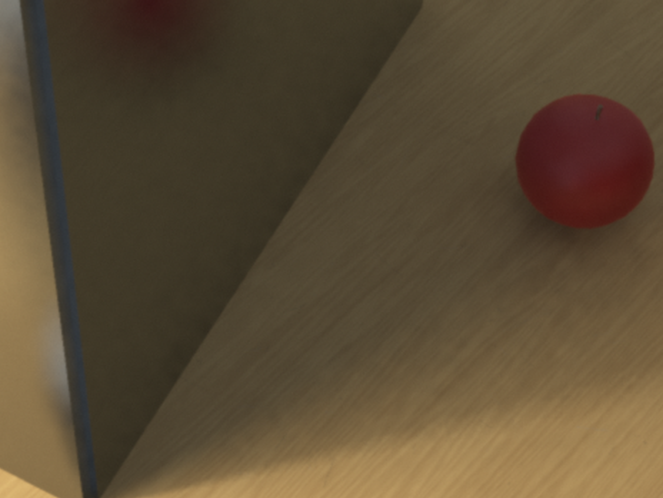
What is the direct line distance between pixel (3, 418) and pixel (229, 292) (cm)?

16.4 cm.

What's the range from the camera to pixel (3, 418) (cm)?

72.5 cm.

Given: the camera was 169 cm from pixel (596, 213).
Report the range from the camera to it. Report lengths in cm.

169 cm.

